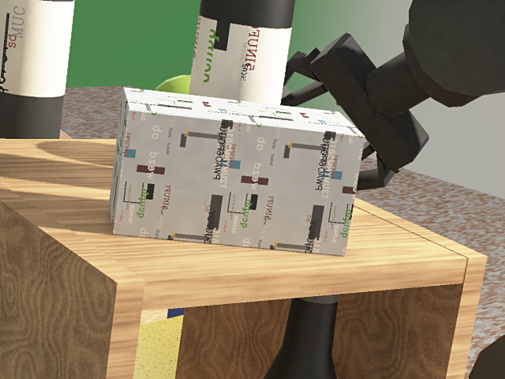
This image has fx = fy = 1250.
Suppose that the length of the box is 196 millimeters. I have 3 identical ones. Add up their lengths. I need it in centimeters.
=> 58.8 cm.
